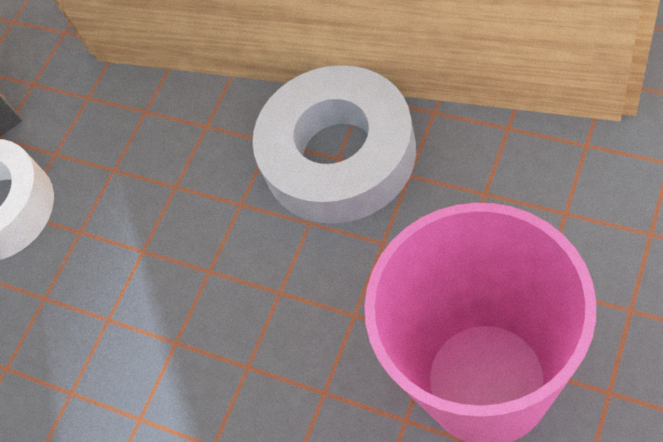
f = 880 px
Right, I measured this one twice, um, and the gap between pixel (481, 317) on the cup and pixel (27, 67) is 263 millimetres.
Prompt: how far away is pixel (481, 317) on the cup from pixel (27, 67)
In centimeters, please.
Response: No need to estimate: it's 26.3 cm.

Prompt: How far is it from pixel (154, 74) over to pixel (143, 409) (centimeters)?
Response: 16.4 cm

